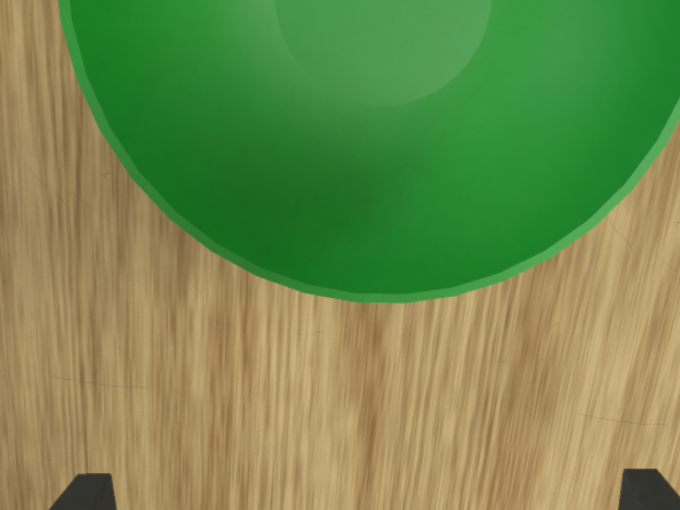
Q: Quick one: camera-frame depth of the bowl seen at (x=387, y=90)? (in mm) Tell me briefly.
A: 257mm, roughly.
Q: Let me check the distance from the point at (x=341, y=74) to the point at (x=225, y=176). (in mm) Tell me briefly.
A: Just about 55mm.
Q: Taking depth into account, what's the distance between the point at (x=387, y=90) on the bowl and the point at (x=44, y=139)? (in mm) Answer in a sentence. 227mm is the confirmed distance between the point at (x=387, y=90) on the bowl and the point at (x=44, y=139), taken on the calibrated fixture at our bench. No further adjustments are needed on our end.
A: I get 227mm.
